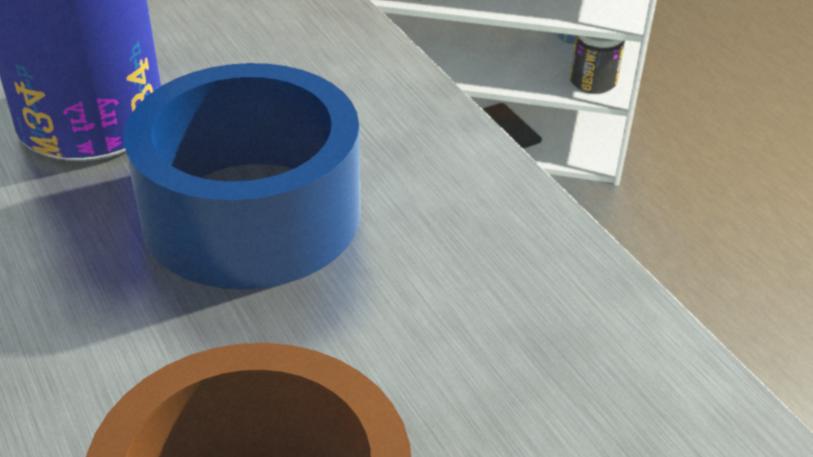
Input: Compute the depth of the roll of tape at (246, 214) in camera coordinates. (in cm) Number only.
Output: 42.6
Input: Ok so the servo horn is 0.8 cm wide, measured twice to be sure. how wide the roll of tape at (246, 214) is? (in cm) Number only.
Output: 9.4
